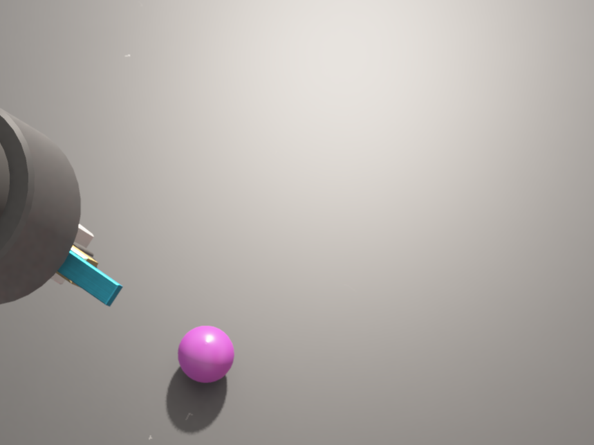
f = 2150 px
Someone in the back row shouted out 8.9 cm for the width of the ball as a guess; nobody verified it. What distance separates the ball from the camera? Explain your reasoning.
Actual span ~ 2.8 cm
Edge pixels: (177, 354), (233, 354)
Span in pixels = 233 - 177 = 56 px
Depth = focal length * actual span / span in pixels = 2150 * 2.8 / 56 = 107.5 cm
